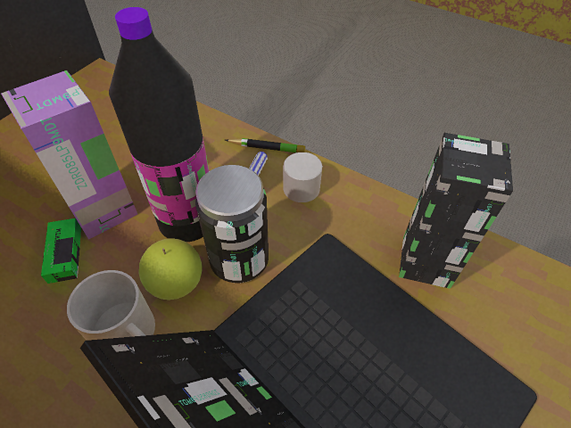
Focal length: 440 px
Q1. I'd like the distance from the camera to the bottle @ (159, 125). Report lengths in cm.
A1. 45.5 cm

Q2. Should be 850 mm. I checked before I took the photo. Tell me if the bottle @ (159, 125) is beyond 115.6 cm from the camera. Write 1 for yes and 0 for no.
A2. 0

